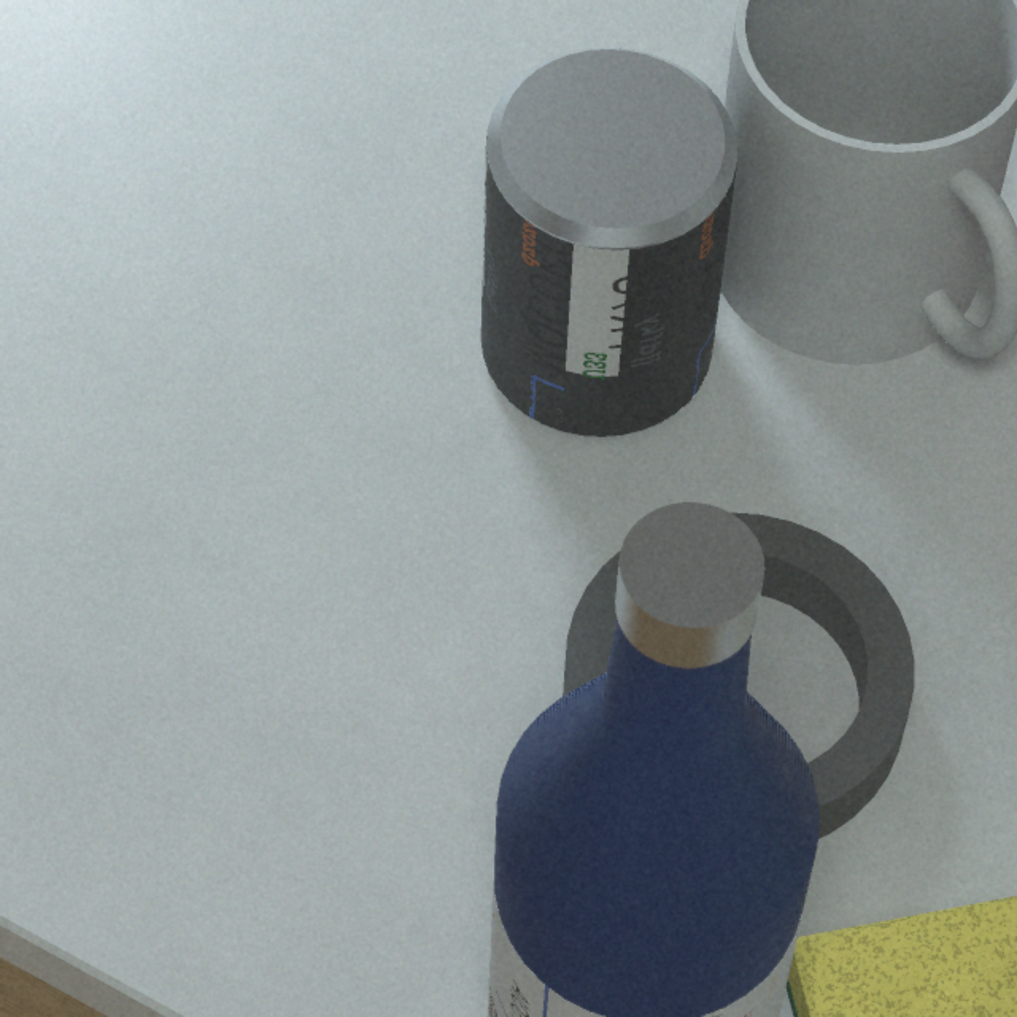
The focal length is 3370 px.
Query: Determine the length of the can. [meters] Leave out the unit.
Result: 0.13
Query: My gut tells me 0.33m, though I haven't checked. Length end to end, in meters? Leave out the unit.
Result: 0.13
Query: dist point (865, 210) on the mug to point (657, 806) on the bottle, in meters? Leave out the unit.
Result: 0.32
